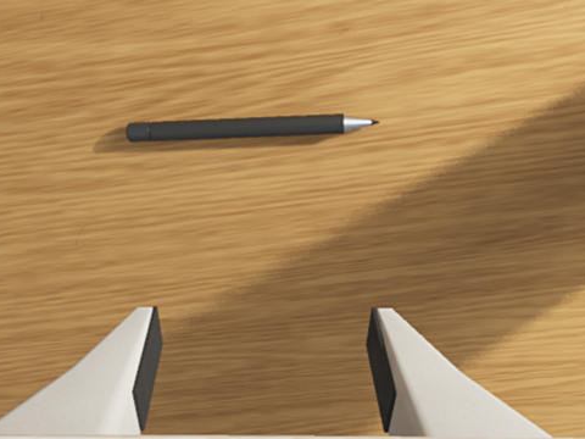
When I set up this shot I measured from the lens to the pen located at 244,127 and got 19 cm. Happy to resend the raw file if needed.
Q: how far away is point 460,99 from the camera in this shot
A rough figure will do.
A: The depth is 20 cm.
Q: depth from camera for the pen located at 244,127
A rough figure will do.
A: Depth: 19 cm.
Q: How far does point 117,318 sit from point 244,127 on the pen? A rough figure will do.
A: I get 11 cm.
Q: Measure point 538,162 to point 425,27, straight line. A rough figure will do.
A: It comes to 7 cm.
